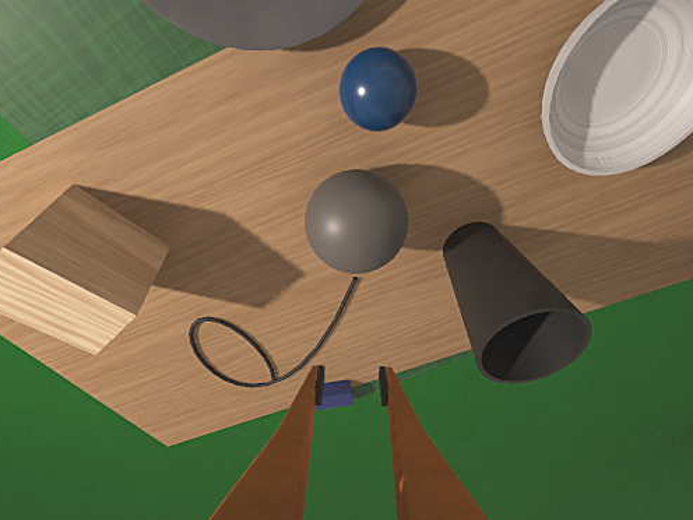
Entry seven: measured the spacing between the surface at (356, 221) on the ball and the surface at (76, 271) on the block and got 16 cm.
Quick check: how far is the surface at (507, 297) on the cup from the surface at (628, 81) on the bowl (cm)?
15.7 cm
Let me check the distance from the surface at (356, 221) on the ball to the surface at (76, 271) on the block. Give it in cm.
16 cm
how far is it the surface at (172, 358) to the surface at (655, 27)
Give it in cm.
43.3 cm
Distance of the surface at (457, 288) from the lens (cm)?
26.5 cm
